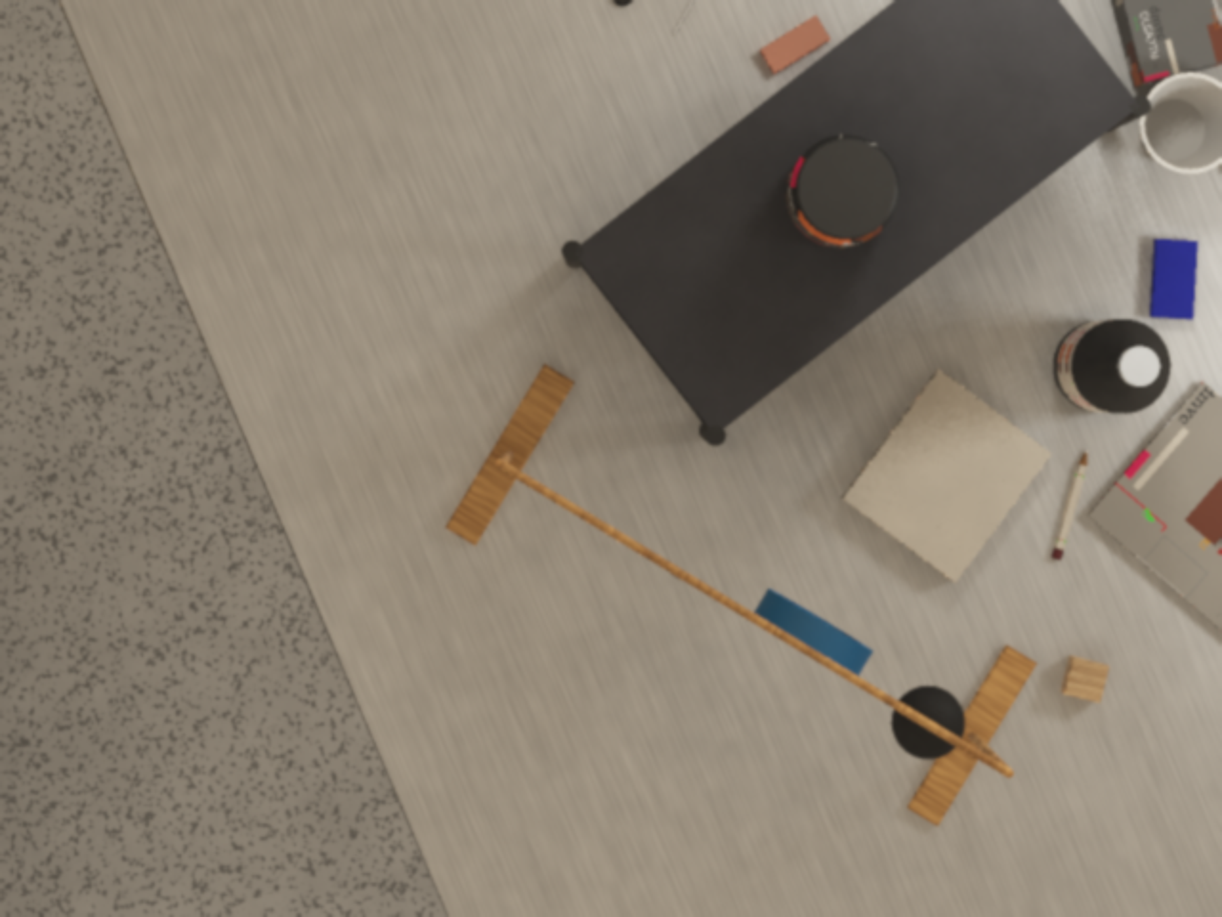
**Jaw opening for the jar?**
0.08 m

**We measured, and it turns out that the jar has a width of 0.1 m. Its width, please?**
0.1 m

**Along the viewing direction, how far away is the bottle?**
4.19 m

